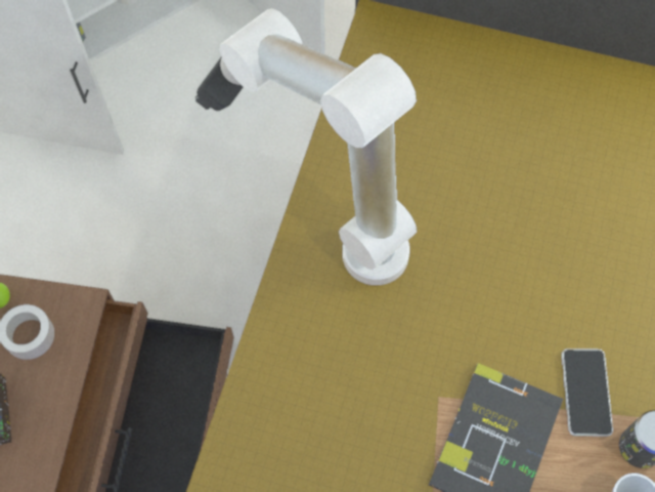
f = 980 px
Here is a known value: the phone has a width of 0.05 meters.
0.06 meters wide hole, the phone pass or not yes
